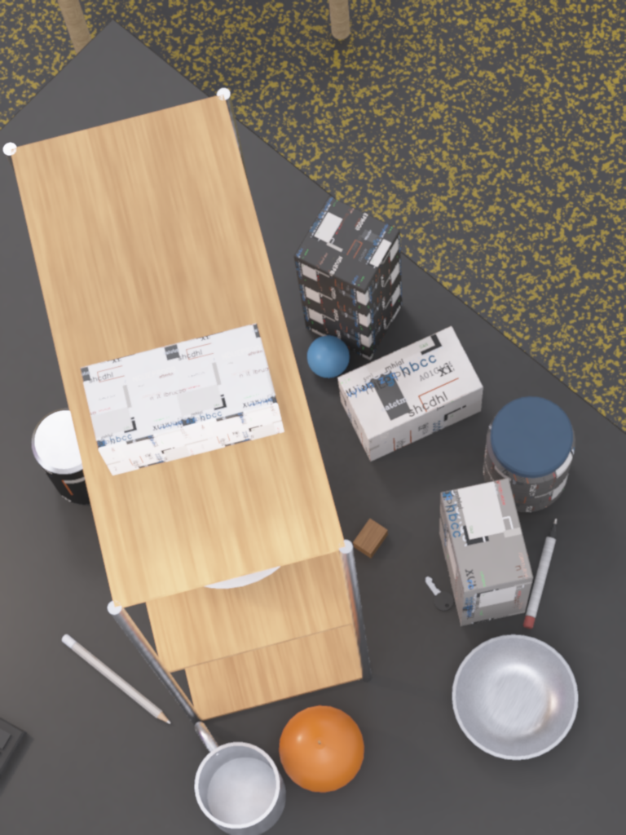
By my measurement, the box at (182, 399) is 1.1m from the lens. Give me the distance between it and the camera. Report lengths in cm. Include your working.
Depth ≈ 110.0 cm (as stated)
There's nothing to calculate: the depth is 110.0 cm.
